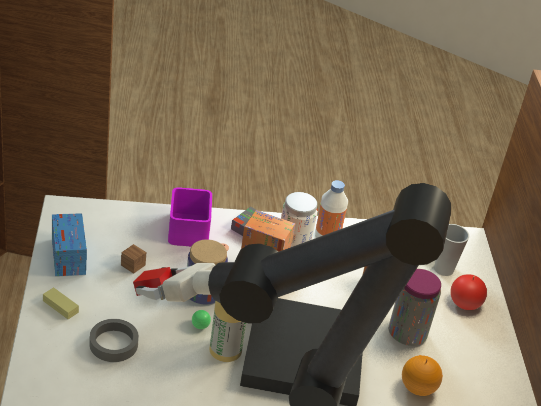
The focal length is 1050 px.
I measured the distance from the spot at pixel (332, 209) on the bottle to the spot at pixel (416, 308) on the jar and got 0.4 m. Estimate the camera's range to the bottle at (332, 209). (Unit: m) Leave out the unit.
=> 2.7
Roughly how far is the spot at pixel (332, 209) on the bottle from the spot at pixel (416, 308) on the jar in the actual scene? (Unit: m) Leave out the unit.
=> 0.4
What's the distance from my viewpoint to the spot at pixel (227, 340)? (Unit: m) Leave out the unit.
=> 2.4
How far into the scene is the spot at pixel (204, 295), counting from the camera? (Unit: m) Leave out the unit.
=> 2.5
